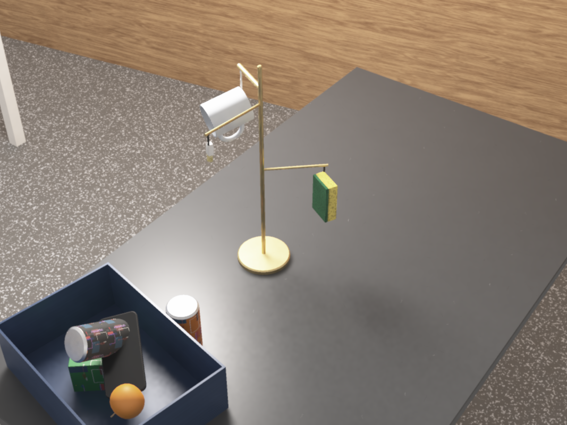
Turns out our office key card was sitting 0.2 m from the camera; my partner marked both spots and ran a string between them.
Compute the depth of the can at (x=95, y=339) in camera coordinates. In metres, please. ~1.52 m
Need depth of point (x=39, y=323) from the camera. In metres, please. ~1.69 m
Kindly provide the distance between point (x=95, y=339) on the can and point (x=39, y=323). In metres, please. ~0.23 m
